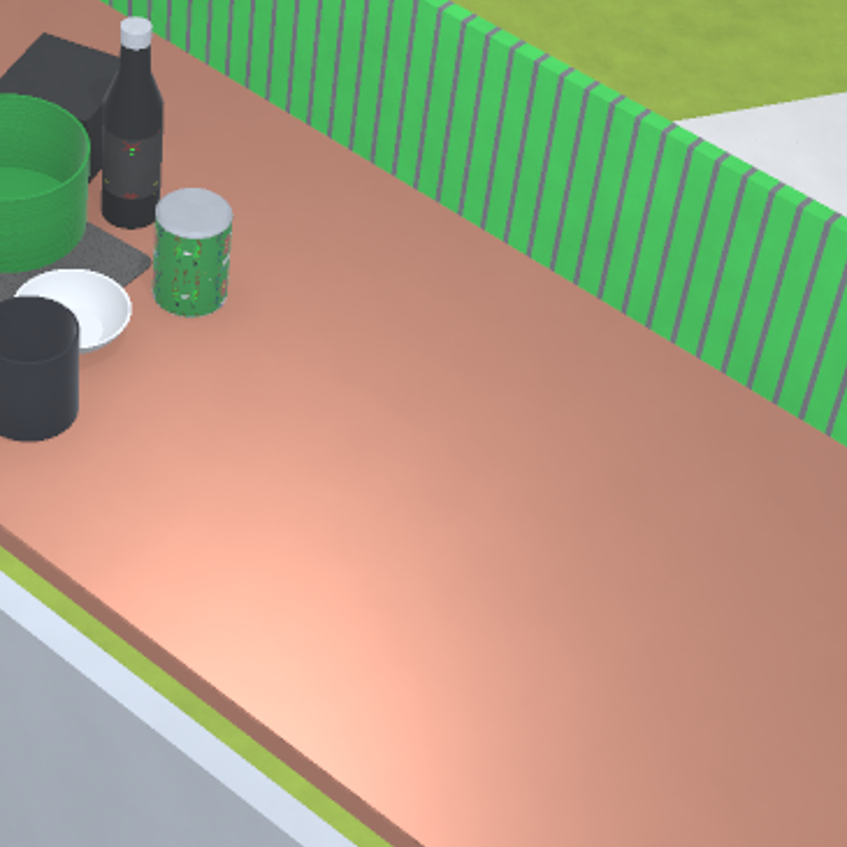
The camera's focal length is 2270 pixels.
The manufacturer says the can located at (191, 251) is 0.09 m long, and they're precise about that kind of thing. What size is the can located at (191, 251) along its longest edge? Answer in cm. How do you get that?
Actual span = 9.0 cm (as stated)
There's nothing to calculate: the length is 9.0 cm.
